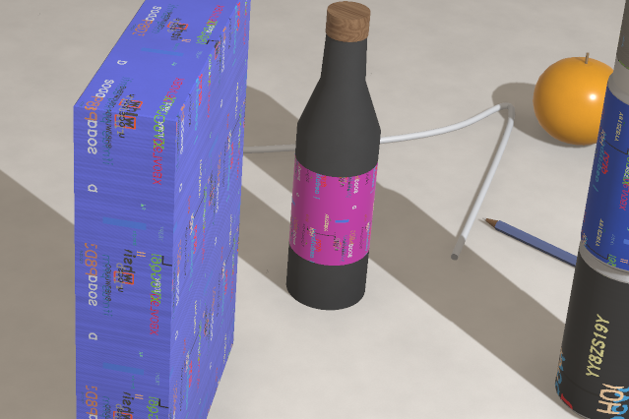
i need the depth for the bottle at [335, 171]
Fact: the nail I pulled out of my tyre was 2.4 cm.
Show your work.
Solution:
Real span ≈ 5.8 cm
Endpoints: (296, 152), (377, 158)
Apparent span = √((377 - 296)² + (158 - 152)²) = 81 px
Focal length ≈ 1450 px
Depth = focal length · real span / apparent span = 1450 · 5.8 / 81 = 103.8 cm
